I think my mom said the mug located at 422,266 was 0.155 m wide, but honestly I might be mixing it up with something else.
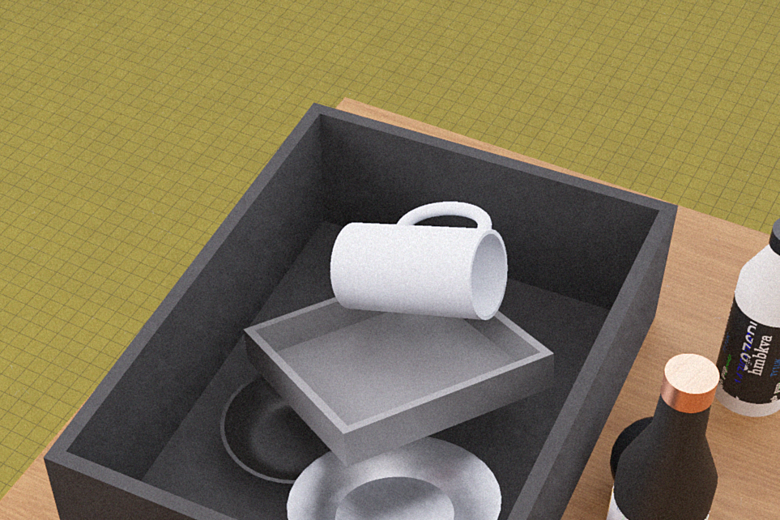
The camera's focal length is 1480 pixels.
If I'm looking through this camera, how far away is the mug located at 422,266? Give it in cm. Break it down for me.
Physical span: about 12.9 cm
Edges: (332, 249), (506, 264)
Apparent span = sqrt((506 - 332)^2 + (264 - 249)^2) = 175 px
Depth = focal length * physical span / apparent span = 1480 * 12.9 / 175 = 109.1 cm
